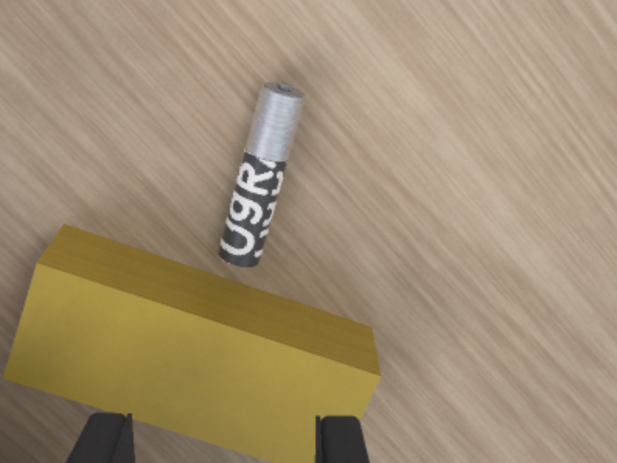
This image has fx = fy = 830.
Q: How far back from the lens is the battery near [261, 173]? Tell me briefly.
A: Around 19.2 cm.
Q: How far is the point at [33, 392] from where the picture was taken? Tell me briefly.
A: Looks like 22.6 cm.
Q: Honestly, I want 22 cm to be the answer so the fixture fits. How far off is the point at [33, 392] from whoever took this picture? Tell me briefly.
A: 22.6 cm, roughly.
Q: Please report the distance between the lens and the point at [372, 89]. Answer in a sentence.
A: The point at [372, 89] sits about 19.5 cm away.
